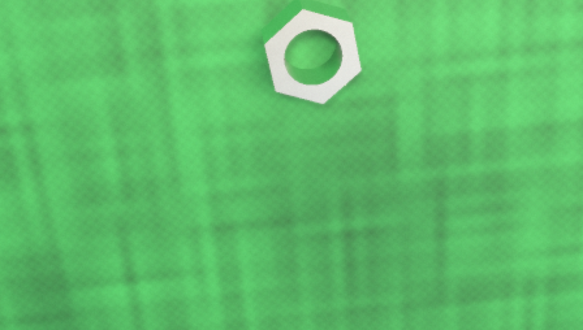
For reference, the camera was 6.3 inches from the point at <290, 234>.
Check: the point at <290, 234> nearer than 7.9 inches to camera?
Yes.
